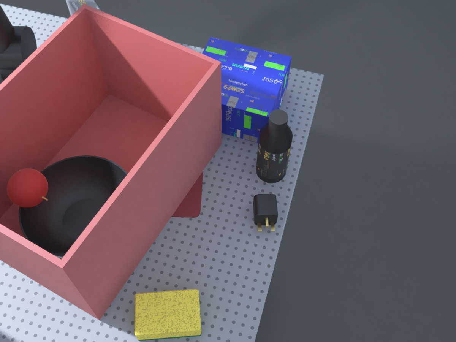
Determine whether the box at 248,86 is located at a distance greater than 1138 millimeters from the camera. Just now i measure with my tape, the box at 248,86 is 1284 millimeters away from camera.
yes
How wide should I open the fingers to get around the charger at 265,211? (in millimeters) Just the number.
54
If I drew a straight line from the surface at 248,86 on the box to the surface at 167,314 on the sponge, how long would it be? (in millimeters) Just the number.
572
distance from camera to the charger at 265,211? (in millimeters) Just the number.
1180
